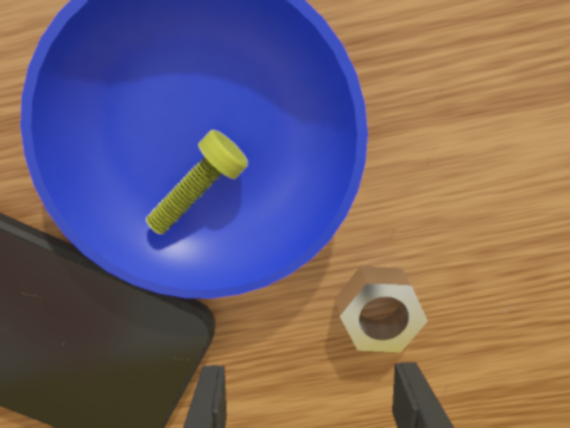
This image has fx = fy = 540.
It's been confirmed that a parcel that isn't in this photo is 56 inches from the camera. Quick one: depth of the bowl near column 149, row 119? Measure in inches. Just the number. 6.6
